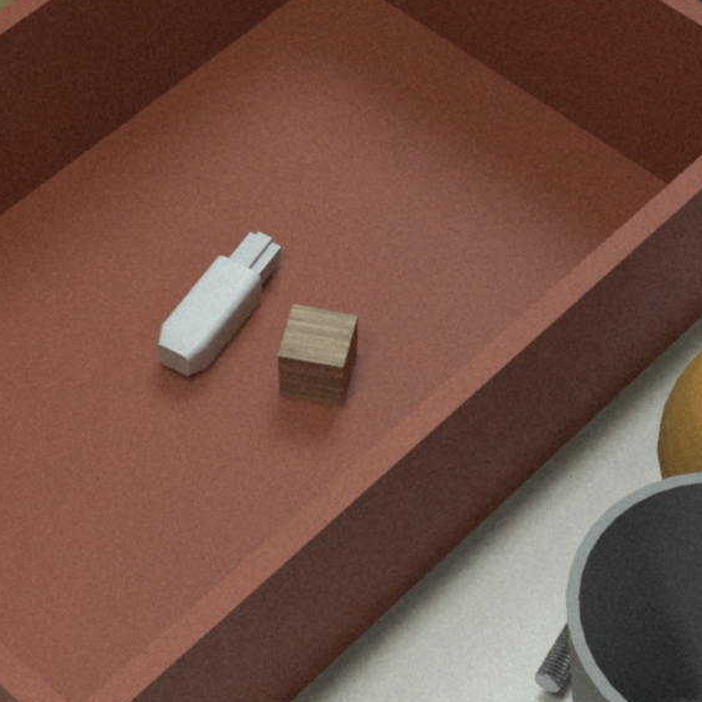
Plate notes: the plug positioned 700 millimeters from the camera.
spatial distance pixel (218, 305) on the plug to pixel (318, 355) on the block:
44 millimeters
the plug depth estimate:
700 millimeters
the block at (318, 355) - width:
25 millimeters
